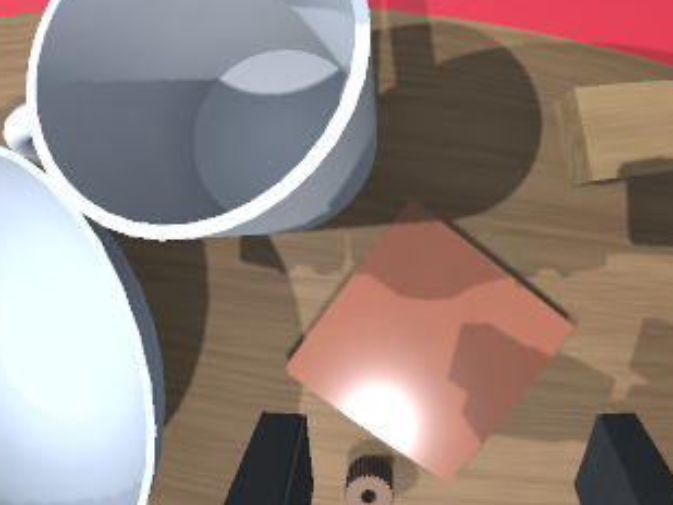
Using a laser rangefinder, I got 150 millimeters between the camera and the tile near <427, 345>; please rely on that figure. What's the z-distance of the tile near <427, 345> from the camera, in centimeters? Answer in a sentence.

The camera is 15 cm from the tile near <427, 345>.

